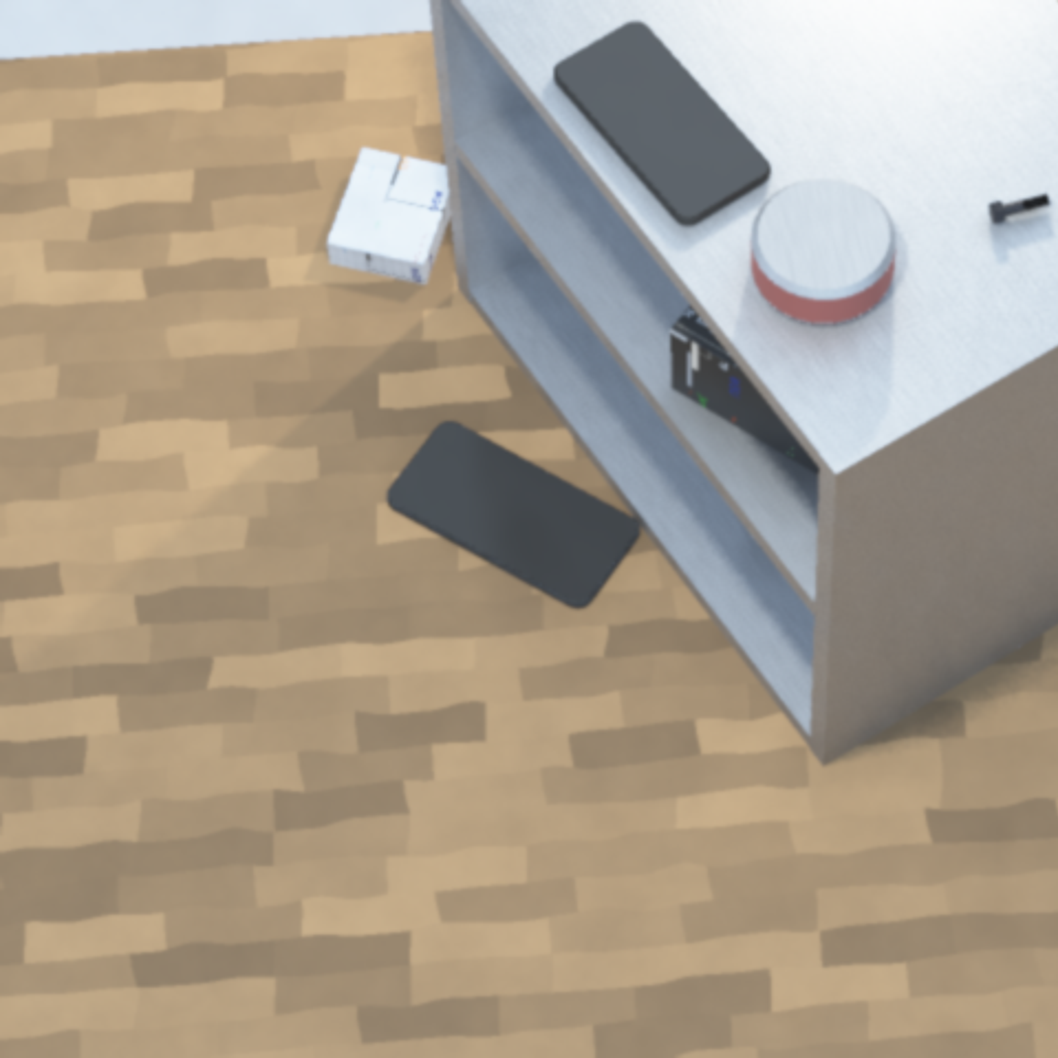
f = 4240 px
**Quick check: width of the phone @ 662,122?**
Just about 7 centimetres.

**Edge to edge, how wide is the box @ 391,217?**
Somewhere near 7 centimetres.

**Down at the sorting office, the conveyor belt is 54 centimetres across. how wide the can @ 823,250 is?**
That'd be about 8 centimetres.

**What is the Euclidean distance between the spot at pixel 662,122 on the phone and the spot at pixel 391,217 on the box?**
Estimated: 44 centimetres.

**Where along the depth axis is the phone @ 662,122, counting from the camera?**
It's 254 centimetres away.

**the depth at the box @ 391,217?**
I'd estimate 292 centimetres.

